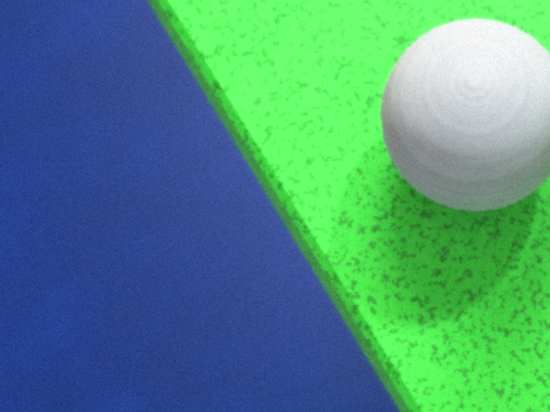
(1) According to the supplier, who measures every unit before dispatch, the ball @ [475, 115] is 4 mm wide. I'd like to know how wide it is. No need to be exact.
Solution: About 4 cm, going by the photo. Is 4 mm a typo?
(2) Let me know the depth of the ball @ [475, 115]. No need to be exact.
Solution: 52 cm
